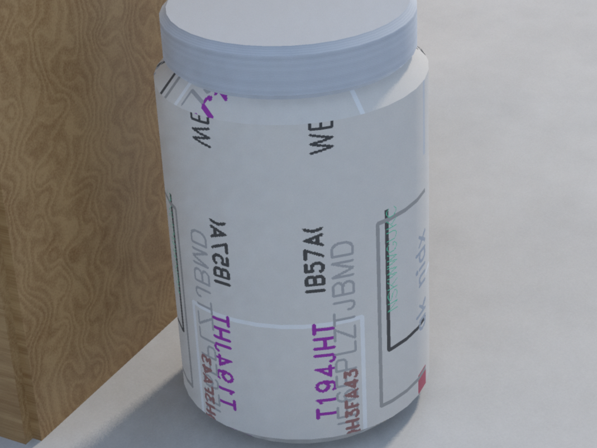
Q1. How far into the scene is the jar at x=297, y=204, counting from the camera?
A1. 39.4 cm.

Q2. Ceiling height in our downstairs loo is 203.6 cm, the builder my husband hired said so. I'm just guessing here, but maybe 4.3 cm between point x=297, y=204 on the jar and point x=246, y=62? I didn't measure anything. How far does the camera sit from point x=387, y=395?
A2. 43.5 cm.

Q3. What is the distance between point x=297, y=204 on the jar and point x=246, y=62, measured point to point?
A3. 4.1 cm.

